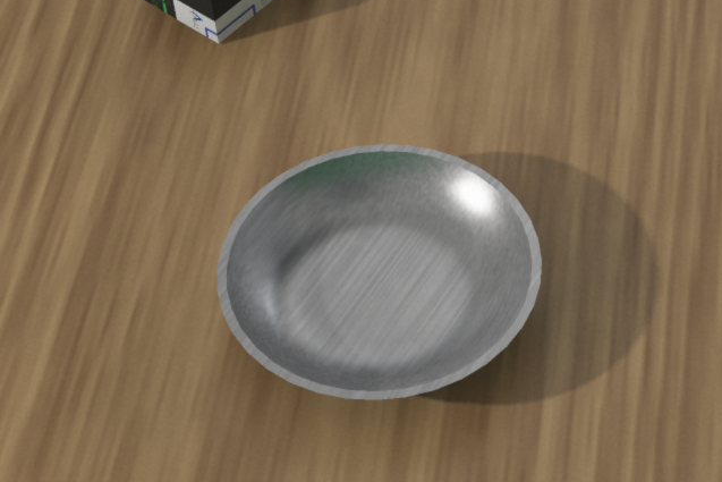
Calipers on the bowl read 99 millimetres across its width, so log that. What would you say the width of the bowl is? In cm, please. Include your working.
Actual size = 9.9 cm (as stated)
So the width is 9.9 cm.
